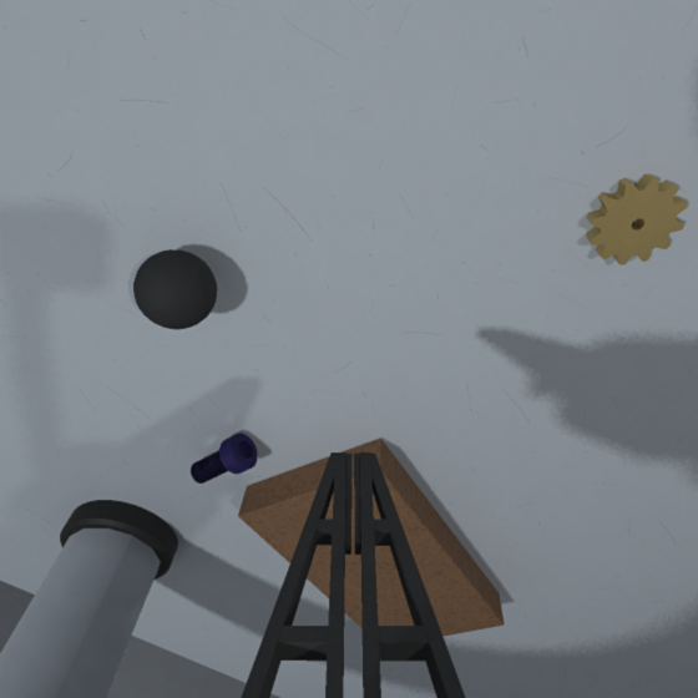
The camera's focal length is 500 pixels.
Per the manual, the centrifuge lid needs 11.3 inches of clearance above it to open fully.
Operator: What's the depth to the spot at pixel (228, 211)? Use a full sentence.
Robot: Measured from the camera, the spot at pixel (228, 211) is 9.7 inches away.
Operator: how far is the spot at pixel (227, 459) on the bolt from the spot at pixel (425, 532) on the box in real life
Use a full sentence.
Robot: The Euclidean distance from the spot at pixel (425, 532) on the box to the spot at pixel (227, 459) on the bolt measures 5.6 inches.
